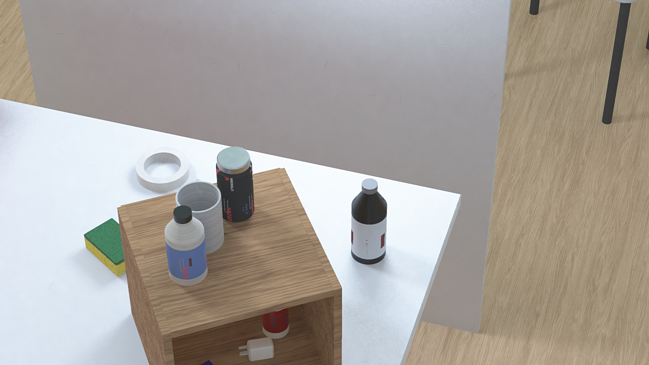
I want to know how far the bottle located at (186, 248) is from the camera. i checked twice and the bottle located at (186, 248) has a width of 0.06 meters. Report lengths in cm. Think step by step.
Physical size = 6.0 cm (your figure)
Edge pixels: (166, 247), (205, 243)
Size in the image = sqrt((205 - 166)^2 + (247 - 243)^2) = 39 px
Focal length ≈ 1540 px
Distance from the camera = focal length * physical size / size in the image = 1540 * 6.0 / 39 = 236.9 cm
